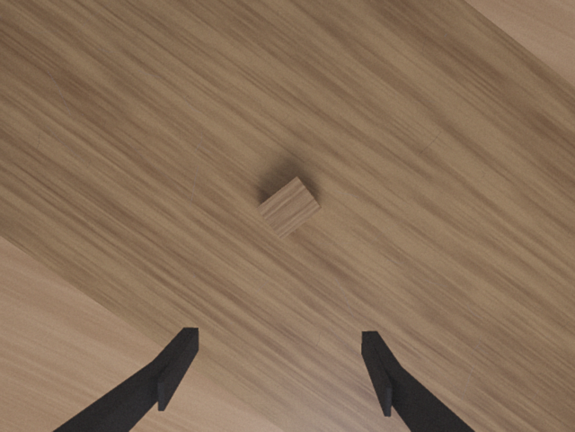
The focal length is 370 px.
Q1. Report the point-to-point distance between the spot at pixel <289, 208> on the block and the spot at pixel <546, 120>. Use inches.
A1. Estimated: 6.3 inches.

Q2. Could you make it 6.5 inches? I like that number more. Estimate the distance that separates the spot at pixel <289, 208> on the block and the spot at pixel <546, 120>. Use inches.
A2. About 6.3 inches.

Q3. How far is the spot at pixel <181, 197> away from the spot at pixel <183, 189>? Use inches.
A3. It comes to 0.2 inches.

